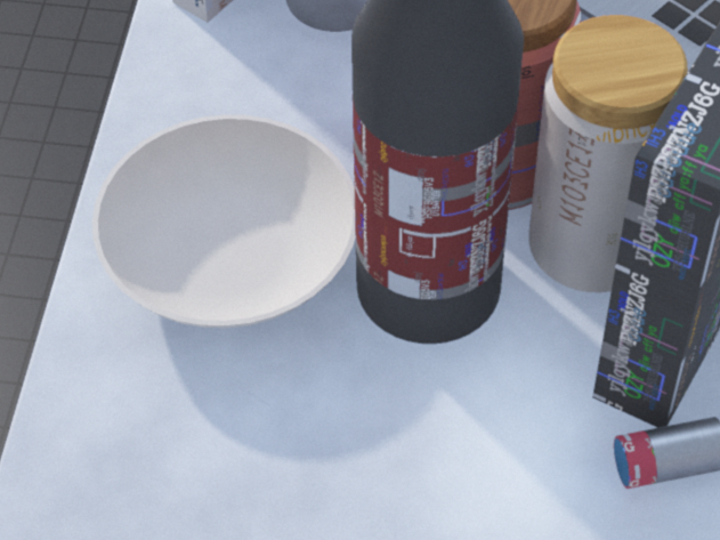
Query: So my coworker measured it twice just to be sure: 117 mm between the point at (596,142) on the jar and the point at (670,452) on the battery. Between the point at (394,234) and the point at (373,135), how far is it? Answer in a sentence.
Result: In the real scene, the point at (373,135) and the point at (394,234) are separated by 50 mm, point to point.
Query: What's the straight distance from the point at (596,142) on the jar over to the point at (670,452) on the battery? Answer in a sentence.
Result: Taking depth into account, the point at (596,142) on the jar and the point at (670,452) on the battery are 117 mm apart.
